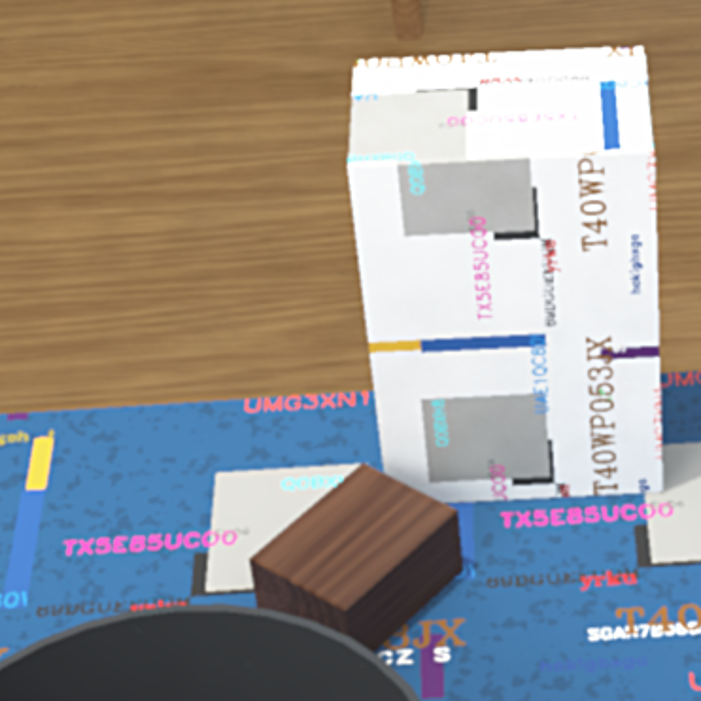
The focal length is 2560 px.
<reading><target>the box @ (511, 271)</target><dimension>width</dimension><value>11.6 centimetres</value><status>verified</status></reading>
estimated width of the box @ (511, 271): 11.6 centimetres
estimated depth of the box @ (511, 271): 101.1 centimetres
